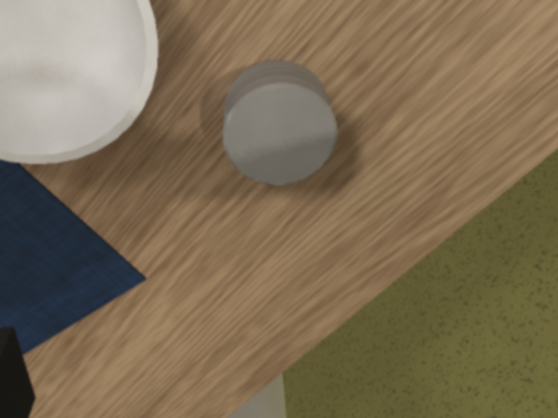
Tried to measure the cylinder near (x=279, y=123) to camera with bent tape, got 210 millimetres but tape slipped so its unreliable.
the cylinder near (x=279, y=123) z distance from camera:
164 millimetres
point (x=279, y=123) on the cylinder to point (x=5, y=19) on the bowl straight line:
85 millimetres
